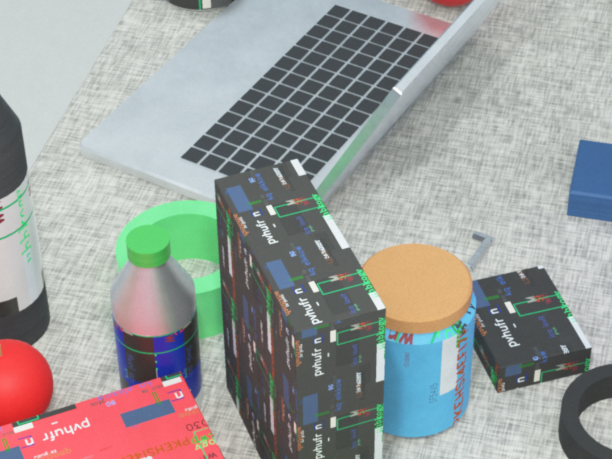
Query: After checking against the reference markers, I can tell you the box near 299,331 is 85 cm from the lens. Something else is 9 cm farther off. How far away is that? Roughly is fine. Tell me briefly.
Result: Going by the figure you gave, it's 94 cm.
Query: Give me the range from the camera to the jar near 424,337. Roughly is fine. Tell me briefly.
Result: 96 cm from the camera.
